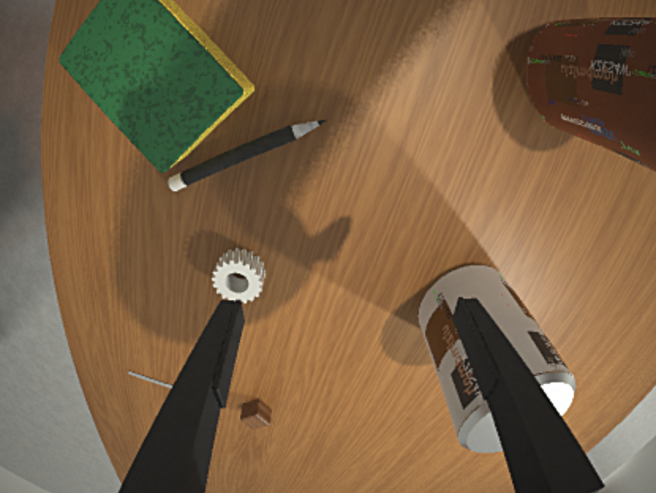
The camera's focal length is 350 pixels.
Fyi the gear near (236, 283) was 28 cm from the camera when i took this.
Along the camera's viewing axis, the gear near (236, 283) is 28 cm out.
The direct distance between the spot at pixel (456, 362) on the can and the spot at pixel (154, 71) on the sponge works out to 27 cm.
